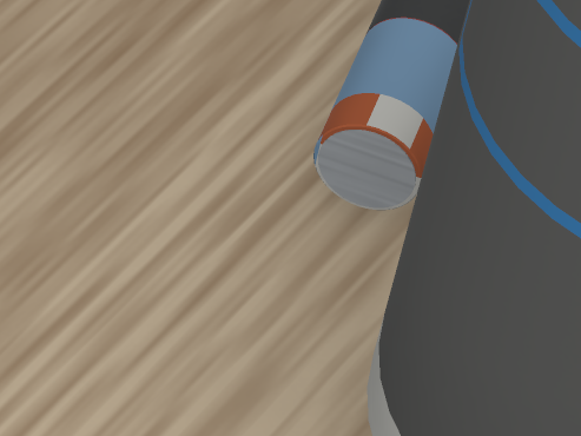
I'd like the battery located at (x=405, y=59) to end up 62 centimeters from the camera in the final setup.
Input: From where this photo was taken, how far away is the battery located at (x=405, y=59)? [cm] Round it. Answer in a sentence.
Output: Along the camera's viewing axis, the battery located at (x=405, y=59) is 50 centimeters out.
